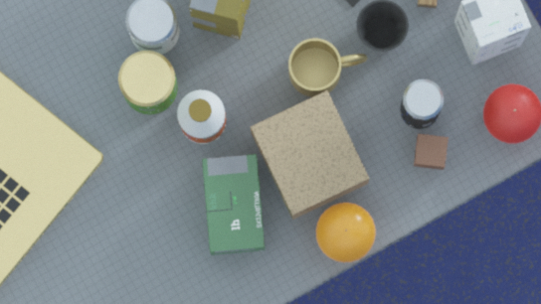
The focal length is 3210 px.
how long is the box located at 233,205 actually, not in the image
around 0.13 m
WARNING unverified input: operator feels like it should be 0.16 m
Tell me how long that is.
around 0.13 m
